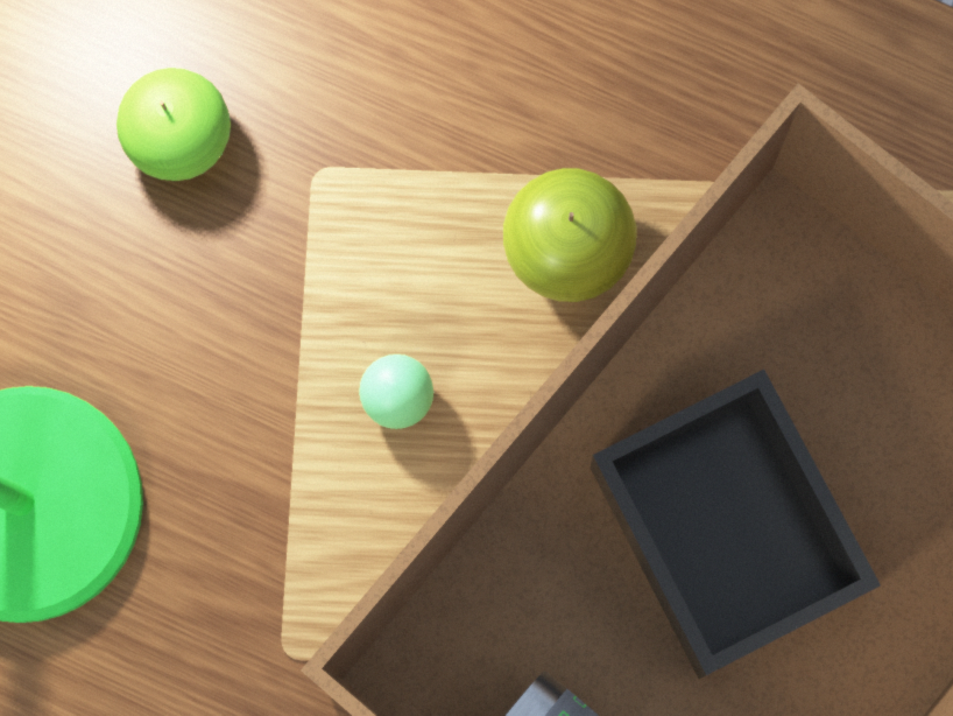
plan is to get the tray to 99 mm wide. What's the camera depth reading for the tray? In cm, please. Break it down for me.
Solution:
True size ≈ 10.4 cm
Edges: (642, 569), (822, 476)
Size in the image = √((822 - 642)² + (569 - 476)²) = 203 px
Focal length ≈ 2080 px
Distance = focal length × true size / size in the image = 2080 × 10.4 / 203 = 106.6 cm
